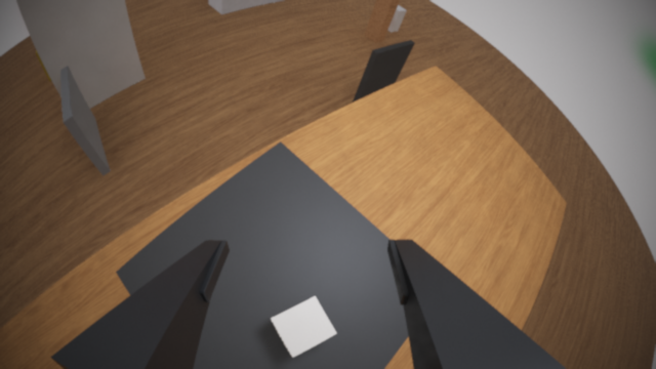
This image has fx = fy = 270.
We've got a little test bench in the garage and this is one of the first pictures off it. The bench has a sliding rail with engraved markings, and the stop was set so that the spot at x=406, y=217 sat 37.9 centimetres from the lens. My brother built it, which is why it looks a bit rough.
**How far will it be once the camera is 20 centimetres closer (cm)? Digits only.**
17.9

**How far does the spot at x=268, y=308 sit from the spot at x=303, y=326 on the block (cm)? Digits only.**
6

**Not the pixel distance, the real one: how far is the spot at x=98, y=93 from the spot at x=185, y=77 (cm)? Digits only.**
57.4

